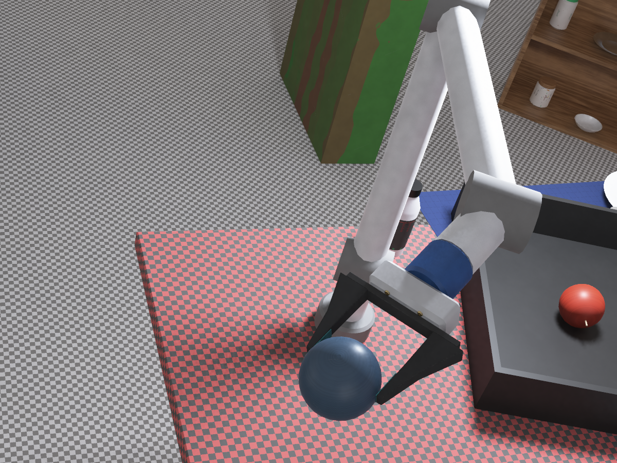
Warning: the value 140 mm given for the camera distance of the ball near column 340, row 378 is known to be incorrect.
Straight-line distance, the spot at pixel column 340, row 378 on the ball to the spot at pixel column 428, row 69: 464 mm.
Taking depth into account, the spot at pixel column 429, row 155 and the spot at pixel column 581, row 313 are 1718 mm apart.
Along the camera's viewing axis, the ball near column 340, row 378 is 710 mm out.
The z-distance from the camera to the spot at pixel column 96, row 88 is 2861 mm.
